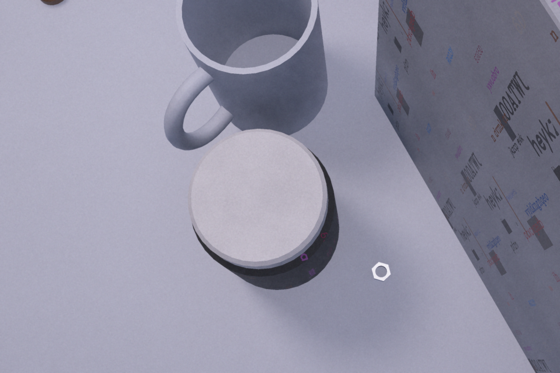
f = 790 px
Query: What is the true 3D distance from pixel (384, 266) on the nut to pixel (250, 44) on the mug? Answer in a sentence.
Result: They're about 0.16 meters apart.
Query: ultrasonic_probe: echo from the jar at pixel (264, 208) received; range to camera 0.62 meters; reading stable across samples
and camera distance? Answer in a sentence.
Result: That's given as 0.62 meters.
